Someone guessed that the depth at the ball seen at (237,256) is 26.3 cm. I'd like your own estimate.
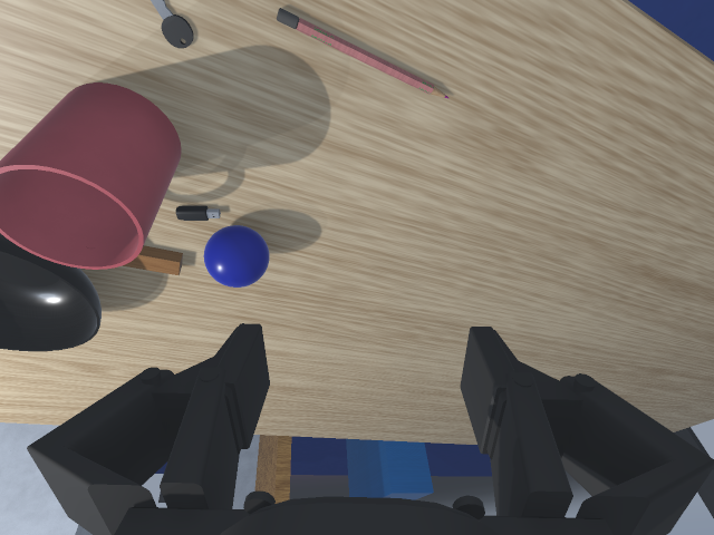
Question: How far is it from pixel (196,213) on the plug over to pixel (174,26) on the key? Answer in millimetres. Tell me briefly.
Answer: That's roughly 166 millimetres.

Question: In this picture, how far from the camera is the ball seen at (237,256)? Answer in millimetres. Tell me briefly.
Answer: That's 360 millimetres.

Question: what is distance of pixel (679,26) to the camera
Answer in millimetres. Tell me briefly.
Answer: About 981 millimetres from the camera.

